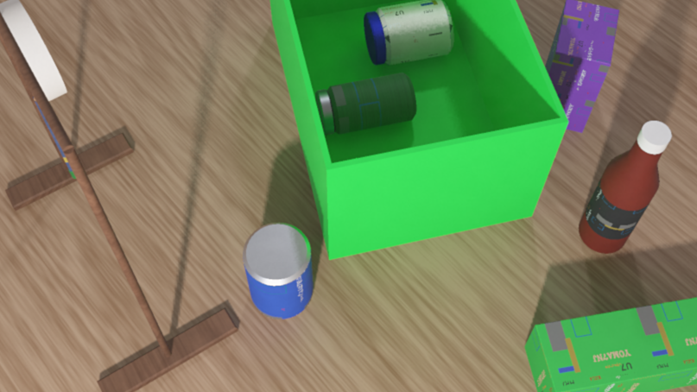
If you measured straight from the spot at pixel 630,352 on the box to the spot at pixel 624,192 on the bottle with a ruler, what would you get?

17.1 centimeters

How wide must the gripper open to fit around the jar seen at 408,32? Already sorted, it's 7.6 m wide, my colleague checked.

That 7.6 m doesn't fit this picture. I'd estimate 7.6 centimeters.

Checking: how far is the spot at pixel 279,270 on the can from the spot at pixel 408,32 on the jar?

38.8 centimeters

